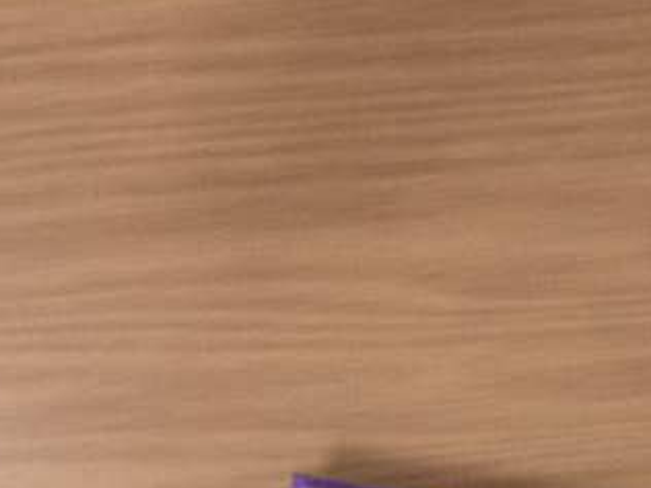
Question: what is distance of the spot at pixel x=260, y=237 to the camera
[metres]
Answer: approximately 0.146 meters

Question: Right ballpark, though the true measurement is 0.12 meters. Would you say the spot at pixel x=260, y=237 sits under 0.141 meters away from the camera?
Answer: yes

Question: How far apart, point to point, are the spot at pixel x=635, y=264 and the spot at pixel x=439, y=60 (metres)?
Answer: approximately 0.039 meters

